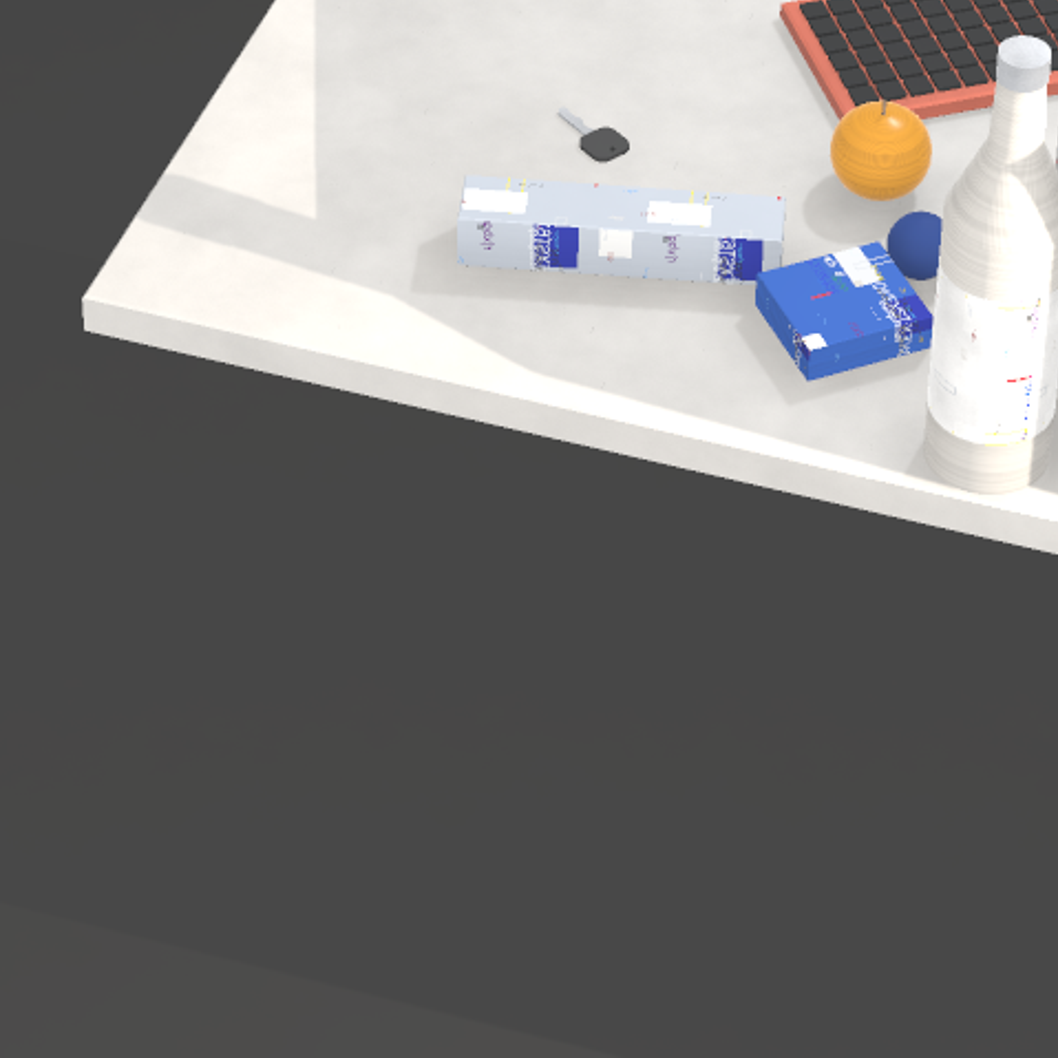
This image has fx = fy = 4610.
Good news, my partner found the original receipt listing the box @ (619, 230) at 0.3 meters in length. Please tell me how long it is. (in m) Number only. 0.3
